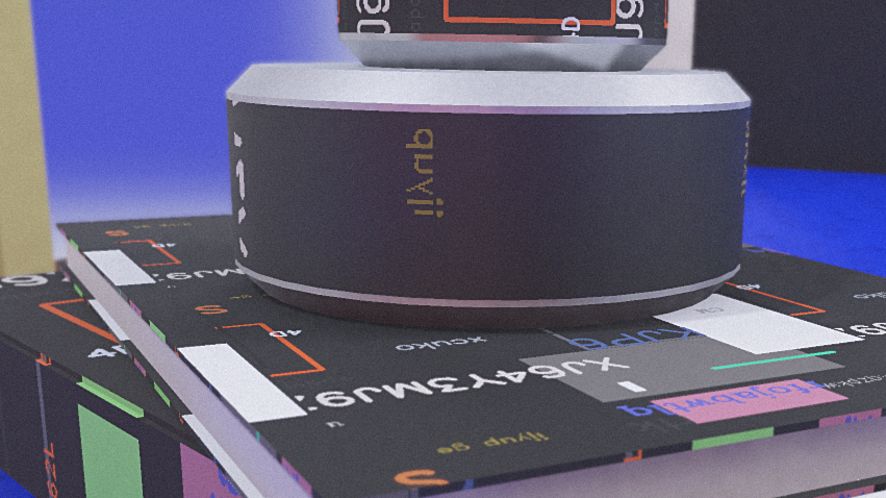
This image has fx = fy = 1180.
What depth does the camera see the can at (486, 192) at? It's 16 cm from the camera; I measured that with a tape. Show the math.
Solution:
Depth = 16.0 cm (your figure)
No estimate is needed, so the answer is 16.0 cm.
